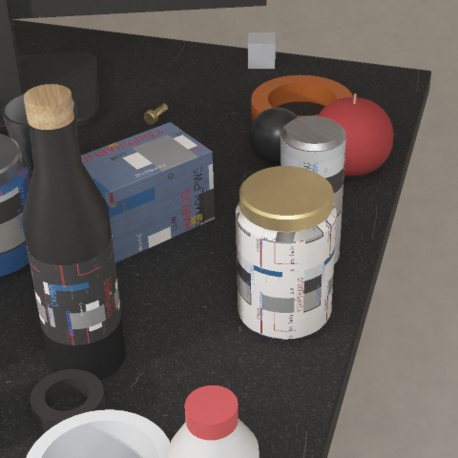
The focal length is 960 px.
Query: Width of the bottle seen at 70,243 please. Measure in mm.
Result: 58
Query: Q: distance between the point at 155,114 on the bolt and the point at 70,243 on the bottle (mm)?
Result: 408
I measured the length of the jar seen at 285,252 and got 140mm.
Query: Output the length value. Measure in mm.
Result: 140
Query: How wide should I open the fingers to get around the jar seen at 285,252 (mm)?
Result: 77
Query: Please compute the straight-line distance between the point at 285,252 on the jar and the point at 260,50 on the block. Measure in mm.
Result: 499
